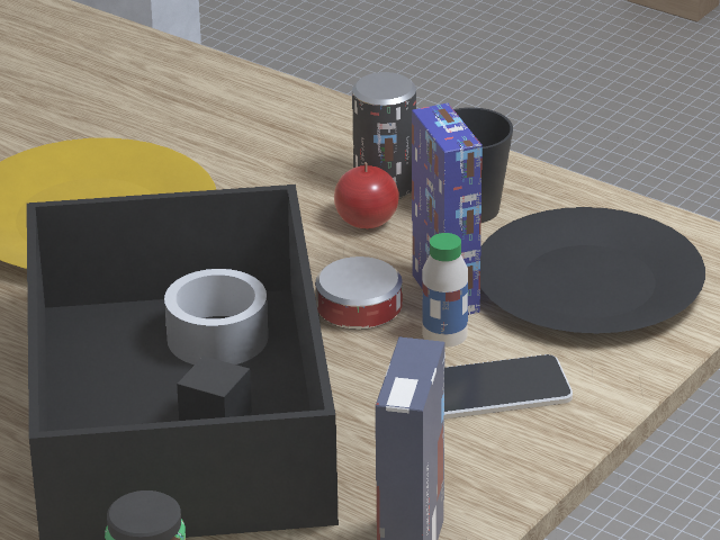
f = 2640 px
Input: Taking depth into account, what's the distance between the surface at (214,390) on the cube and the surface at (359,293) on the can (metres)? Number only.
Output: 0.23
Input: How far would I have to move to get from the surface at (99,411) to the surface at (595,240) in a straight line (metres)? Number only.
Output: 0.56
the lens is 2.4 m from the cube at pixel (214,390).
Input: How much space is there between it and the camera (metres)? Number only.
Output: 2.4
